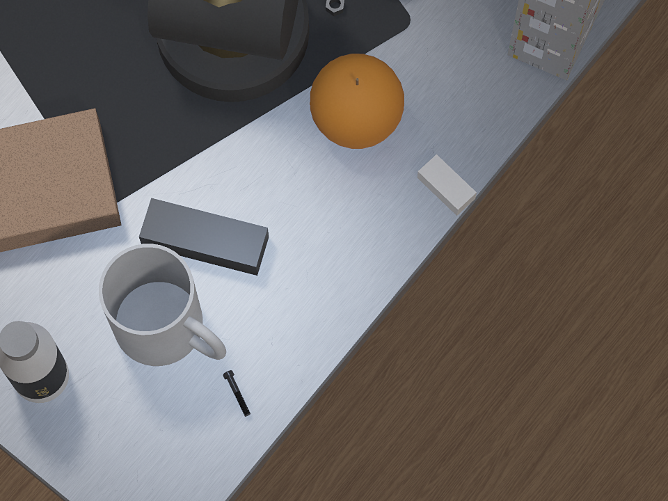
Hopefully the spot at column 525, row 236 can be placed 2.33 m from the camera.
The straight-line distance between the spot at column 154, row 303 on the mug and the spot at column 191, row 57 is 0.22 m.
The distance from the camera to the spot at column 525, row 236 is 2.58 m.
